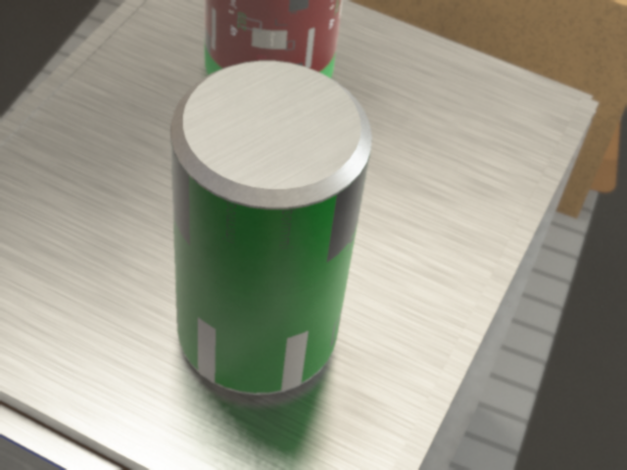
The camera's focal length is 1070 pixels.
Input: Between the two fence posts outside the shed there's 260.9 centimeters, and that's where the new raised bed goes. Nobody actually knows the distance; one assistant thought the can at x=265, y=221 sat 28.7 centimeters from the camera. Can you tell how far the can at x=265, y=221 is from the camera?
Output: 33.6 centimeters
